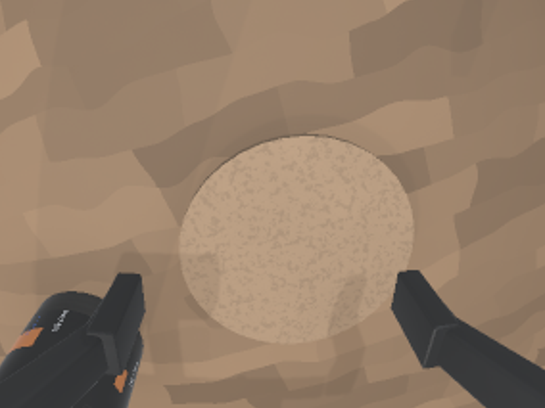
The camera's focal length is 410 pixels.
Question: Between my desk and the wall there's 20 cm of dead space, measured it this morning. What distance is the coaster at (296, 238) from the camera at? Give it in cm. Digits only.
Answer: 16.6

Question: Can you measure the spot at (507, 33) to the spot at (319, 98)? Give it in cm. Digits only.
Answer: 9

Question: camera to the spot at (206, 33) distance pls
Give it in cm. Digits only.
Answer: 13.5

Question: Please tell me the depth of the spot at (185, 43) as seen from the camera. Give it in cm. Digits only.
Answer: 13.6

